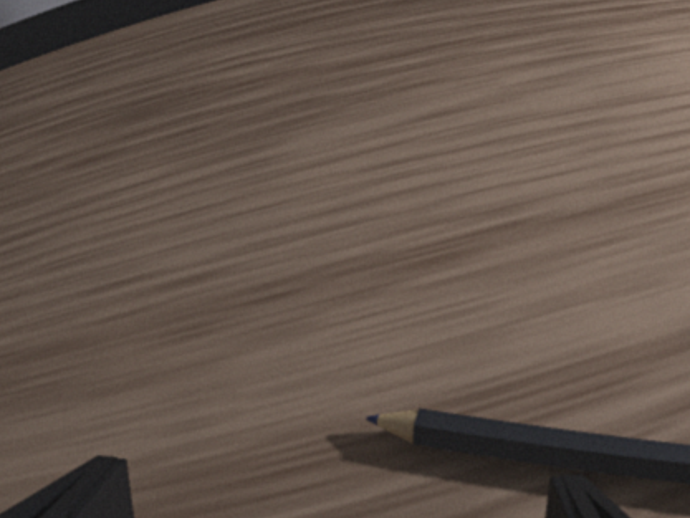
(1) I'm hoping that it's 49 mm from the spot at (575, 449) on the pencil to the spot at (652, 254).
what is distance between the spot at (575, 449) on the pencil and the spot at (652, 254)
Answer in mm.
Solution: They're about 79 mm apart.
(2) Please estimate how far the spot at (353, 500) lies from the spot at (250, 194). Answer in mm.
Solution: About 133 mm.
